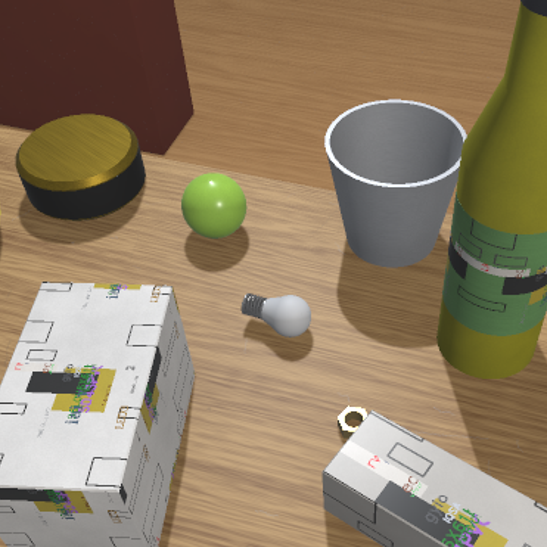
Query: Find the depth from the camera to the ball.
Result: 0.5 m
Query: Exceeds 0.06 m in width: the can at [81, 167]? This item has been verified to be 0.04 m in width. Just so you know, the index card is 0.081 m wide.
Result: no
